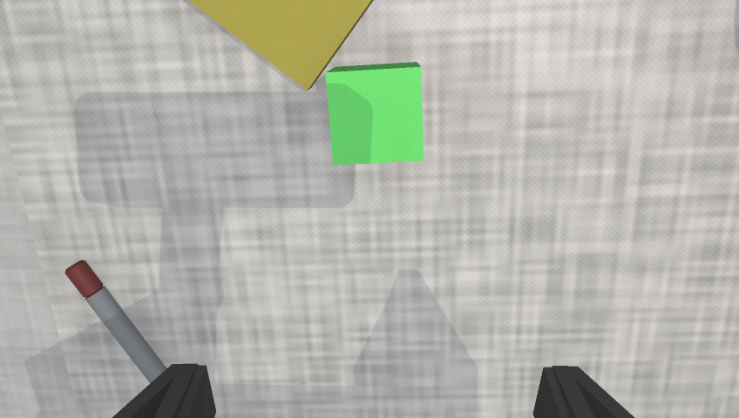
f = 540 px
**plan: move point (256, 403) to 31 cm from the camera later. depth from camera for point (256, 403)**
23.4 cm.

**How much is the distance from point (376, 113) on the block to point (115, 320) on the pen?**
Roughly 13.7 cm in a straight line.

